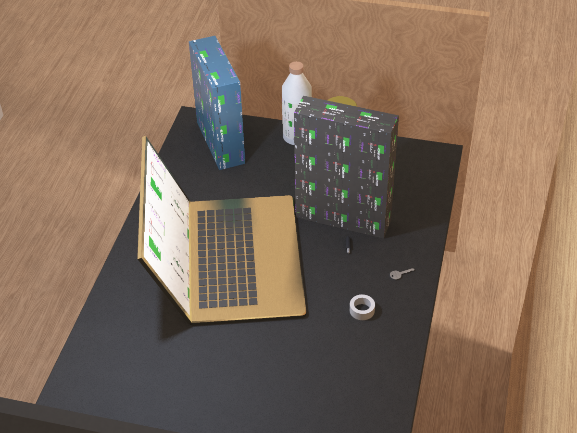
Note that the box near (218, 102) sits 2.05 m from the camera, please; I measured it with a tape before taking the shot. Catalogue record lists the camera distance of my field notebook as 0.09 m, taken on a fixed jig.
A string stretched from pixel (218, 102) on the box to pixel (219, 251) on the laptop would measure 0.3 m.
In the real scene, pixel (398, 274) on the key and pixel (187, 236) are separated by 0.42 m, point to point.
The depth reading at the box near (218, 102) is 2.05 m.
